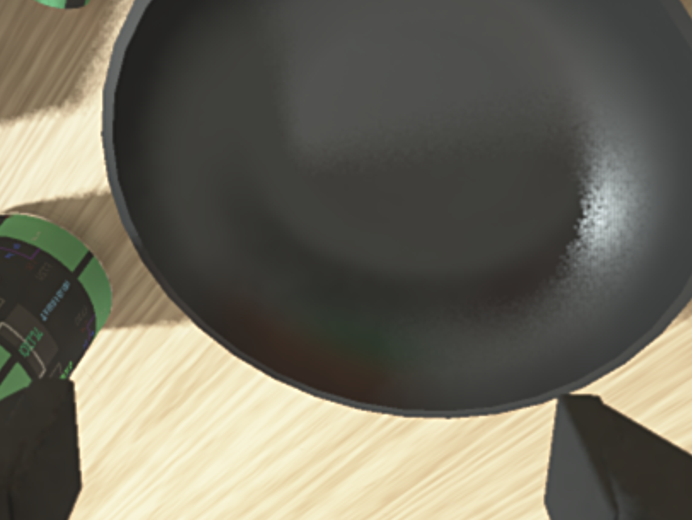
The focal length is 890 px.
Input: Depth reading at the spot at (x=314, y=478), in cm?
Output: I'd say 33.3 cm.
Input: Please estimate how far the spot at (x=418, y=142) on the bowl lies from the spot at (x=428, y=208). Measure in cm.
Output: About 2.1 cm apart.
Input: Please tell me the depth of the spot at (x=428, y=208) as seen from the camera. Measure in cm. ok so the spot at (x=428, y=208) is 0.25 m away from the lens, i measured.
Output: The stated value is 25 cm.
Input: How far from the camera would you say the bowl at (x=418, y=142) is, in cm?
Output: Depth: 23.8 cm.
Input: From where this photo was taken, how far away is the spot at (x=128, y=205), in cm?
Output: It's 23.2 cm away.
